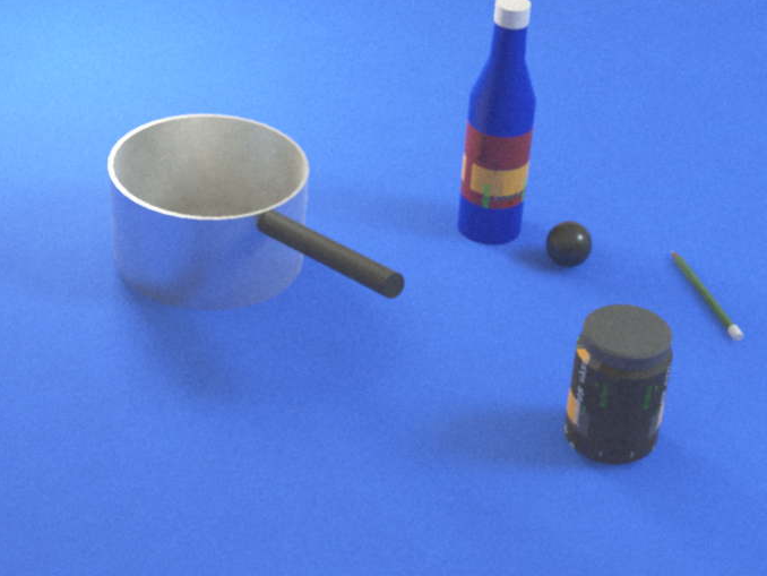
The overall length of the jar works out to 0.13 meters.
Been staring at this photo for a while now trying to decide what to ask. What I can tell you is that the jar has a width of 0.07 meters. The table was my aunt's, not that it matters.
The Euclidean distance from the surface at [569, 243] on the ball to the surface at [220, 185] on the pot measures 0.31 meters.
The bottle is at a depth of 1.58 meters.
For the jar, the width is 0.07 meters.
